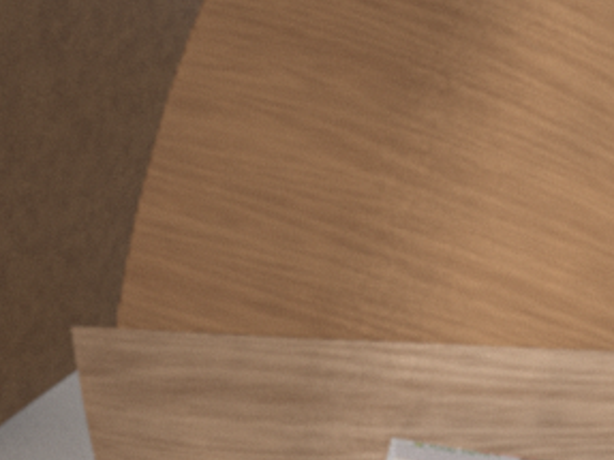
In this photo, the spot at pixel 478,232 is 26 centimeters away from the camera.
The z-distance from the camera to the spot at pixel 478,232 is 26 centimeters.
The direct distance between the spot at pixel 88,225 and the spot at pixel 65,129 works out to 23 centimeters.
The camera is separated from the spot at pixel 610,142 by 24 centimeters.
